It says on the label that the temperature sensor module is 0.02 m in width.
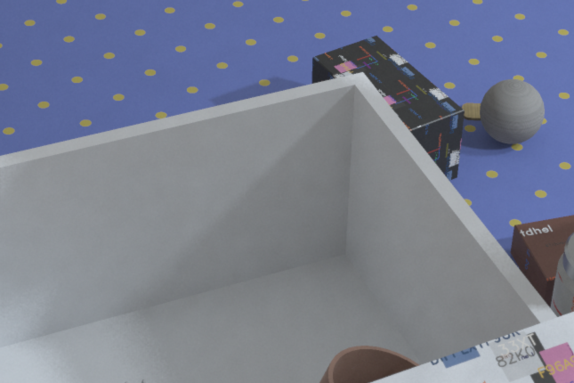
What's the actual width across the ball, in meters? 0.06 m
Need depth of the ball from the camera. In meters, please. 1.44 m
